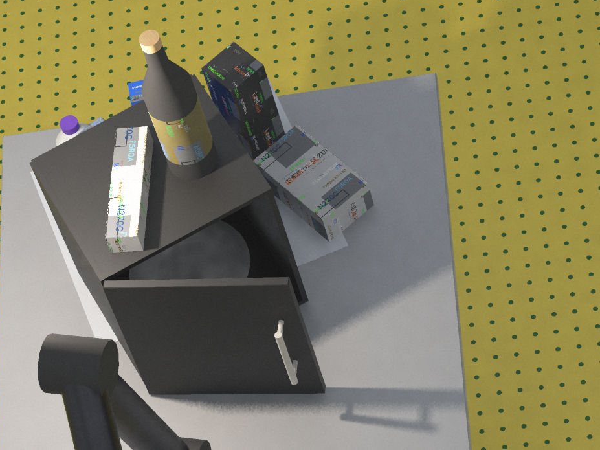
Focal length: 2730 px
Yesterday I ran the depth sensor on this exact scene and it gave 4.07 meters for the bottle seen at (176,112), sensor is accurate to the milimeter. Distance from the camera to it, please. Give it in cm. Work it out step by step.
Distance = 407.0 cm, as given
No estimate is needed, so the answer is 407.0 cm.
